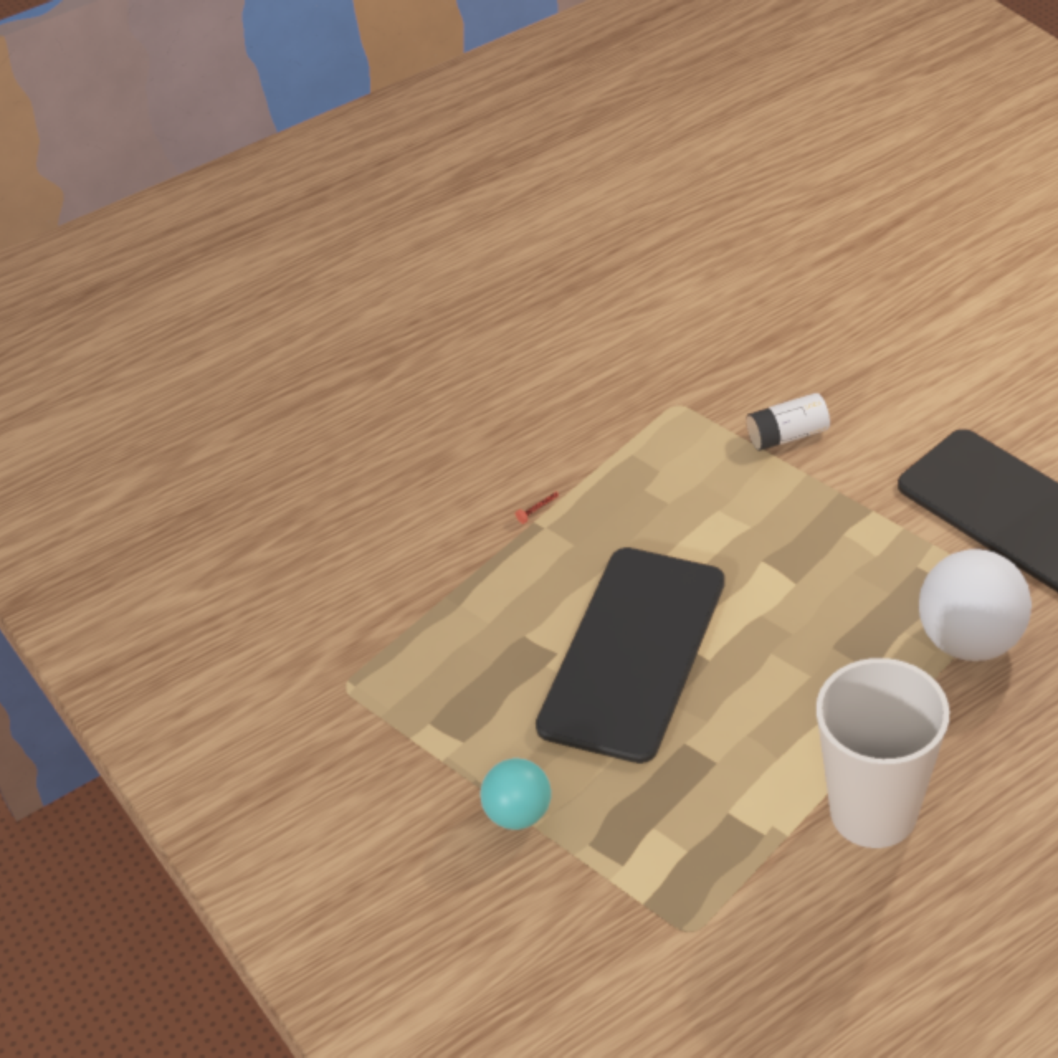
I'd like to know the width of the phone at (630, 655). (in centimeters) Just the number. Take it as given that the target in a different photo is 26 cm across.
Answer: 7.5
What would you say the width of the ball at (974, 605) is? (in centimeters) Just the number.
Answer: 6.5
